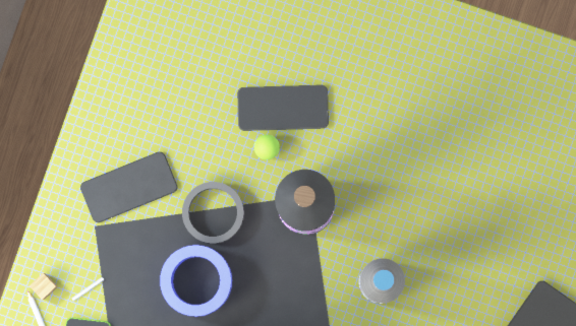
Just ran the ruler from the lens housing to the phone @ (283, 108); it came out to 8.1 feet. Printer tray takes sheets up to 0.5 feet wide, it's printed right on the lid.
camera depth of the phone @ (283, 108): 8.1 feet.
